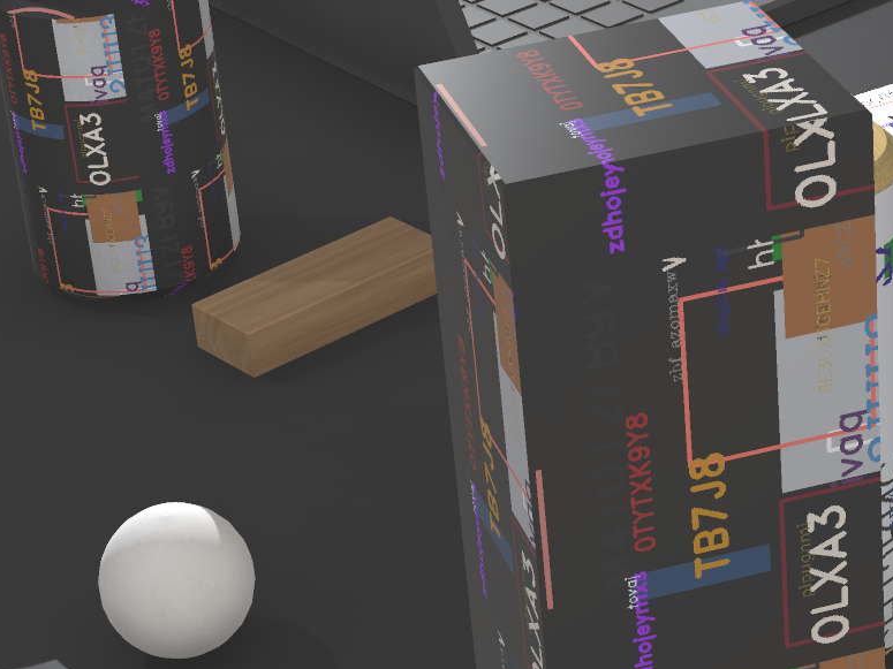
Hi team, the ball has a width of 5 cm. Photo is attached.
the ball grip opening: 5 cm.
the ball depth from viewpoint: 95 cm.
